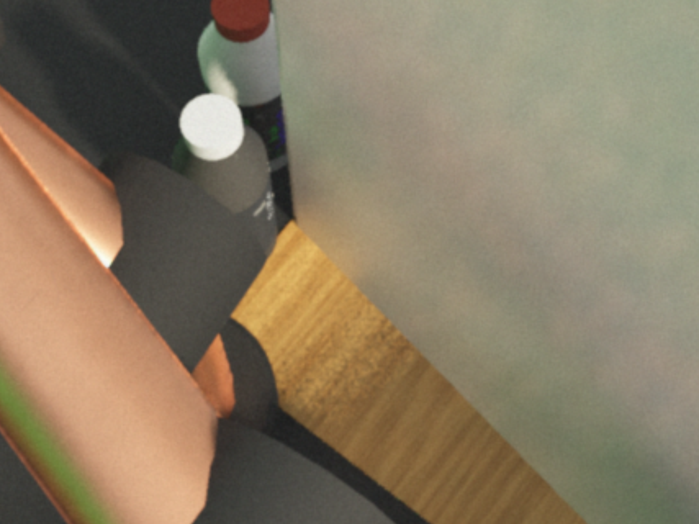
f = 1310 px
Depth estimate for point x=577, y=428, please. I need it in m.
0.624
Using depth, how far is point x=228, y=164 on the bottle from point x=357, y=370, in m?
0.16
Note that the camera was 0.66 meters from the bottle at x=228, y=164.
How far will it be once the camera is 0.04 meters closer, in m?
0.62
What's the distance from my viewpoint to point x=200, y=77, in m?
0.824
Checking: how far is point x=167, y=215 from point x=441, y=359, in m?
0.25
